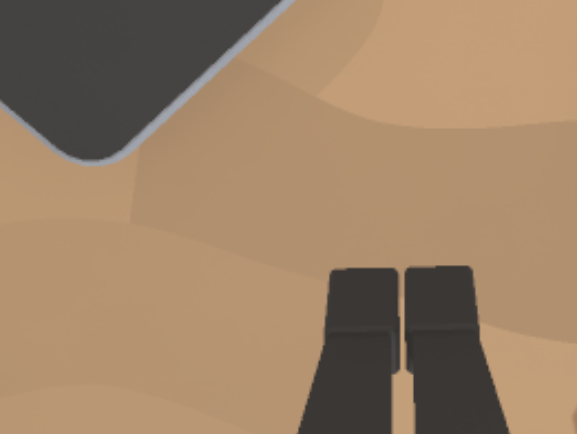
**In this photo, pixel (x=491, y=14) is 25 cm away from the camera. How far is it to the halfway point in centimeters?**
12.5 cm

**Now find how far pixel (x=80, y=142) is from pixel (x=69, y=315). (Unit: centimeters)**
5.3 cm

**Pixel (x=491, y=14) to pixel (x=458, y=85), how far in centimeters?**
1.8 cm

